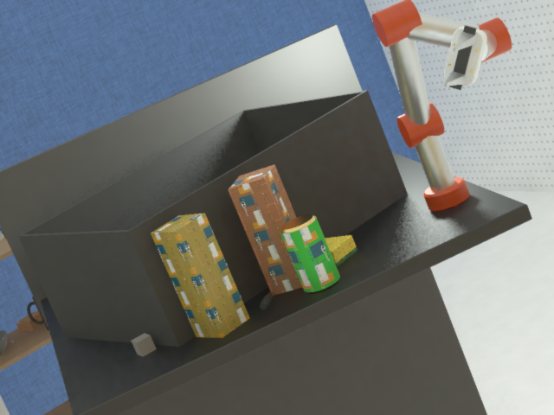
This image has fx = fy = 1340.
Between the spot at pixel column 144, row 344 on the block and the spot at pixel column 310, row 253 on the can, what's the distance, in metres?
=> Approx. 0.33 metres.
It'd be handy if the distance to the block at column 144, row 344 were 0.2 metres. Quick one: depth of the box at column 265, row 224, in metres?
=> Approx. 2.31 metres.
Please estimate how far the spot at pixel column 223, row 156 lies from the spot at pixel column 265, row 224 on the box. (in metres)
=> Approx. 0.56 metres.
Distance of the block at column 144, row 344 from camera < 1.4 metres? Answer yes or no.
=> No.
